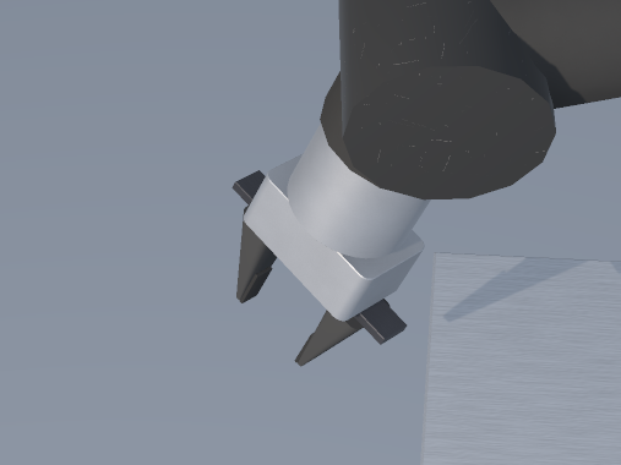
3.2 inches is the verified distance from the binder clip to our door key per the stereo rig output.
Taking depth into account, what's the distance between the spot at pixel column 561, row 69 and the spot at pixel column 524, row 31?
1.1 inches
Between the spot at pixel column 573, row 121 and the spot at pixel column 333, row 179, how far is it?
52.7 inches
